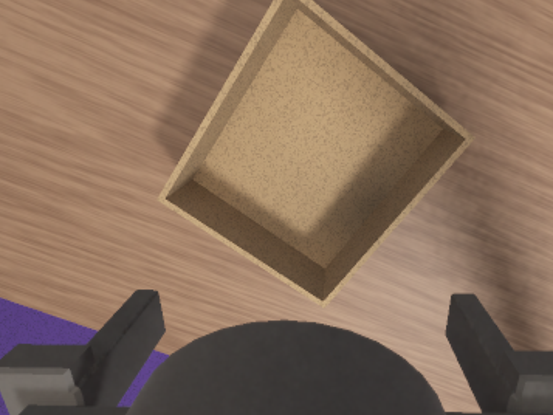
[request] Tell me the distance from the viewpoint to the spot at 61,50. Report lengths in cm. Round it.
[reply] about 37 centimetres
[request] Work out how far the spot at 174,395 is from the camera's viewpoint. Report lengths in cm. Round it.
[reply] about 6 centimetres
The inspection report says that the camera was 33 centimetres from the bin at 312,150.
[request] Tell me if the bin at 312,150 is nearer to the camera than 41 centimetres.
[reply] yes
